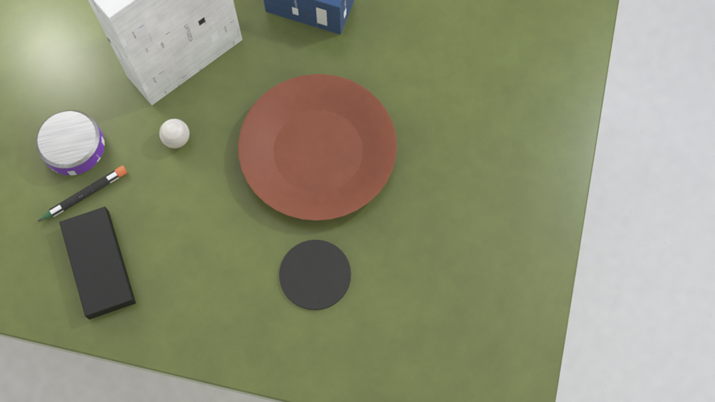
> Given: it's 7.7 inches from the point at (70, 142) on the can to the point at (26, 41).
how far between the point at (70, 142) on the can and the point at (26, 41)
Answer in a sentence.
It comes to 7.7 inches.
